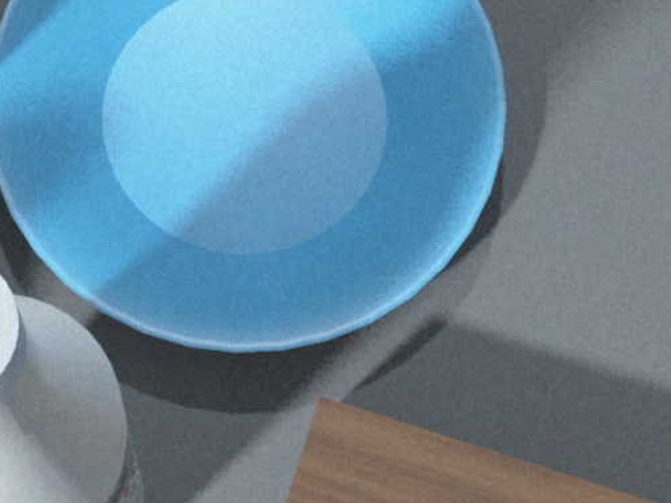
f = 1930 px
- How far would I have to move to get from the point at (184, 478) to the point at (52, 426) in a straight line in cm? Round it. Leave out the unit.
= 17
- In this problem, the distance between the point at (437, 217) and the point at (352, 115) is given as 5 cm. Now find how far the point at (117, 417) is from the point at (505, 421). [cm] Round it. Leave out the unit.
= 19
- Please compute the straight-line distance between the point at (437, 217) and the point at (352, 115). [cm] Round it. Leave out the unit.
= 5
